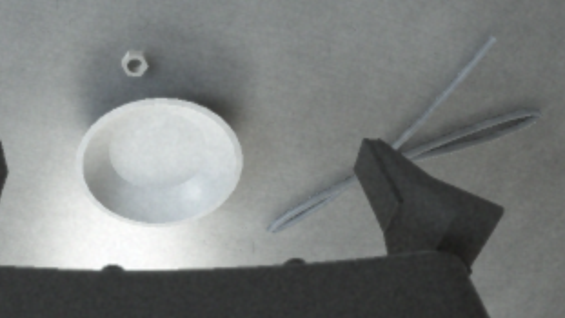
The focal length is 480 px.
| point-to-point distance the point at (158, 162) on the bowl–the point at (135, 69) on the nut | 51 mm. |
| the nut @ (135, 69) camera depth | 192 mm. |
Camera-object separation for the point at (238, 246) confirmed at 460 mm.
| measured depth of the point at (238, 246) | 460 mm. |
